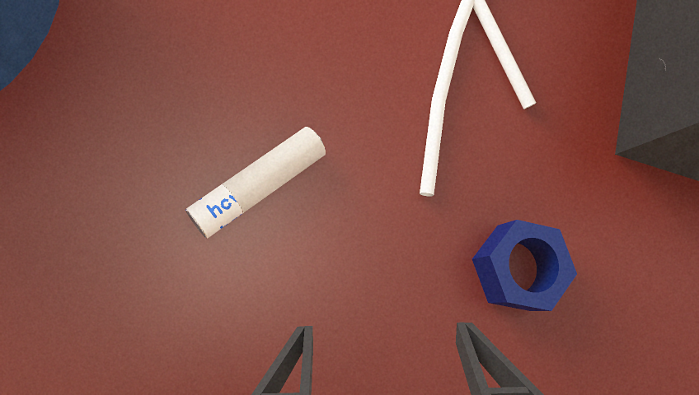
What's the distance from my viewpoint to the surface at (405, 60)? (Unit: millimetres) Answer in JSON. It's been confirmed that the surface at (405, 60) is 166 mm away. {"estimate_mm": 166}
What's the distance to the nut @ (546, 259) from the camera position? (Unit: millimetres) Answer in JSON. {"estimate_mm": 159}
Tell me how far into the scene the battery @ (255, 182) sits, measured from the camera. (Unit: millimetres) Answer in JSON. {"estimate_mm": 143}
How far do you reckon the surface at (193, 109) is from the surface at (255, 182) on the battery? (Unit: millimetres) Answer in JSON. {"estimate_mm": 25}
